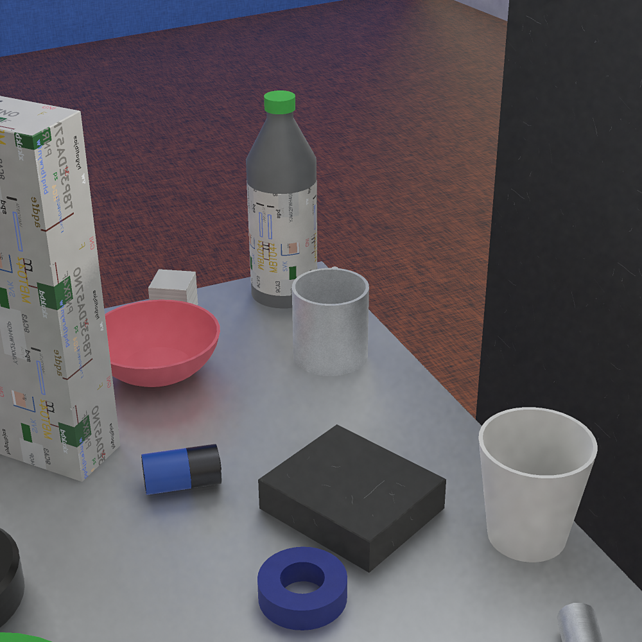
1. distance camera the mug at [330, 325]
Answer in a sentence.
Seen from the camera, the mug at [330, 325] lies at a depth of 103.8 cm.
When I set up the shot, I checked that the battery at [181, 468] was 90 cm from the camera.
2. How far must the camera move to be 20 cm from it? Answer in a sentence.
That would be 70 cm.
